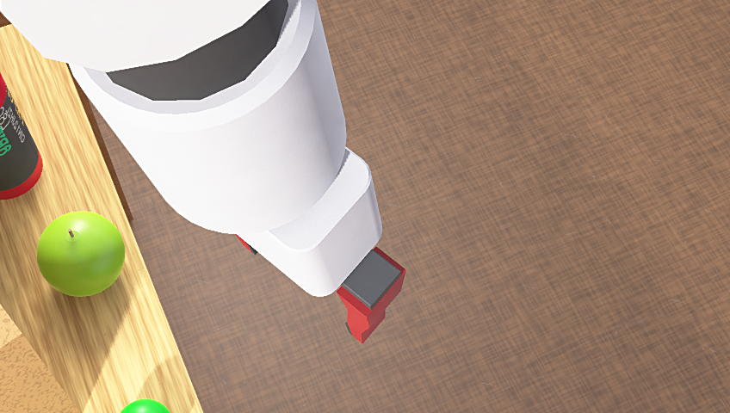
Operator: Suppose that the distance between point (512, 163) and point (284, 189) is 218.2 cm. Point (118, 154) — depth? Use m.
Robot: 2.542 m
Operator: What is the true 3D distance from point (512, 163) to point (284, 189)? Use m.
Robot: 2.182 m
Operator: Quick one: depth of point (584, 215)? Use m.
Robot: 2.485 m
